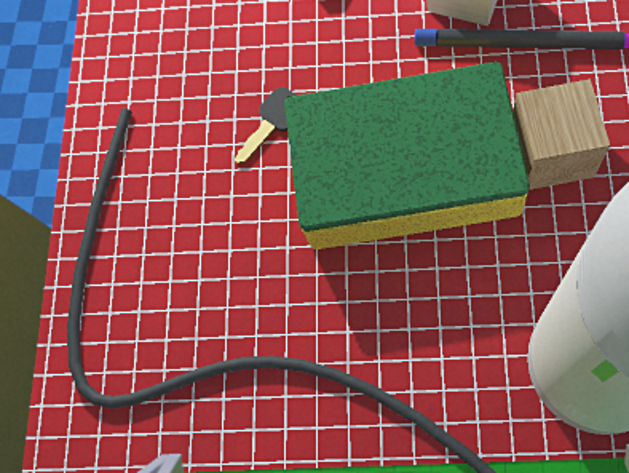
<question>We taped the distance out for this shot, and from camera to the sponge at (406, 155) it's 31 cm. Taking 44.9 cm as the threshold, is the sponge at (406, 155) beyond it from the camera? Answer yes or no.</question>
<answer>No.</answer>
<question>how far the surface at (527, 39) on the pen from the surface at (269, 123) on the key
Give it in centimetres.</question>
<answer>13.4 cm.</answer>
